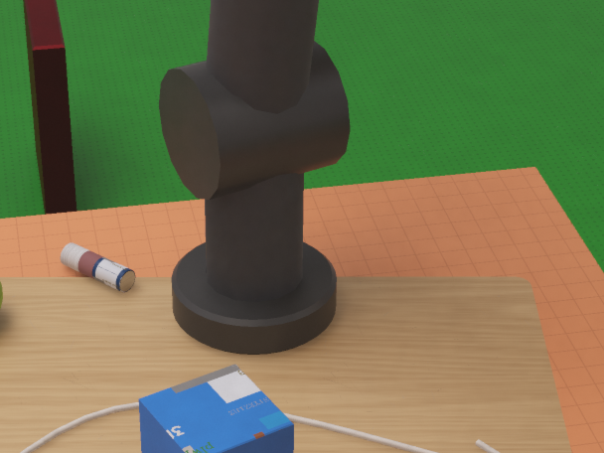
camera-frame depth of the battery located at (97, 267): 4.7 feet
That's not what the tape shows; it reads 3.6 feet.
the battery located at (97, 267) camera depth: 3.6 feet
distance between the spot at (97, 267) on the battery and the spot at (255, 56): 0.7 feet
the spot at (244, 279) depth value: 3.4 feet
